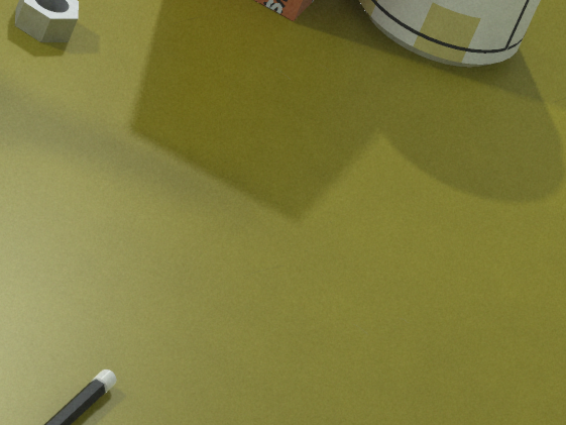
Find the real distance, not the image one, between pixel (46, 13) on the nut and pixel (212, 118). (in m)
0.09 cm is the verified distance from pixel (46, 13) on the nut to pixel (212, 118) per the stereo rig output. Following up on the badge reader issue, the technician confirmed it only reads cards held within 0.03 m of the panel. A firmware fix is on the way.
Roughly 0.09 m. The 0.09 cm figure must have the wrong number or unit.
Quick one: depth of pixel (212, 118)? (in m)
2.56 m.
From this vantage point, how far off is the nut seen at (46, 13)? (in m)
2.56 m.
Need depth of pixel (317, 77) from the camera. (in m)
2.63 m.
